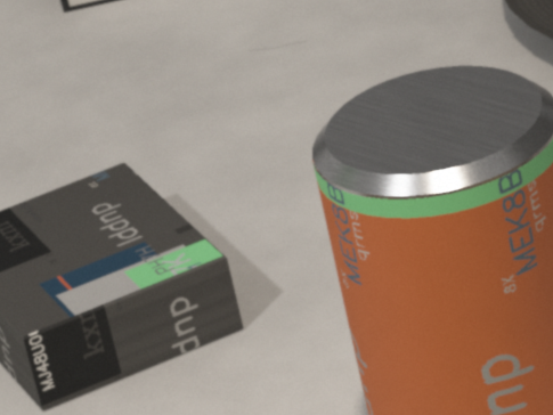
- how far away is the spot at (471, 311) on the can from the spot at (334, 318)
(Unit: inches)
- approx. 7 in
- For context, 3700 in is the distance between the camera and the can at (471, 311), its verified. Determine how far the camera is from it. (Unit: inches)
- It looks closer to 39.1 in, so I'd double-check that 3700 in.
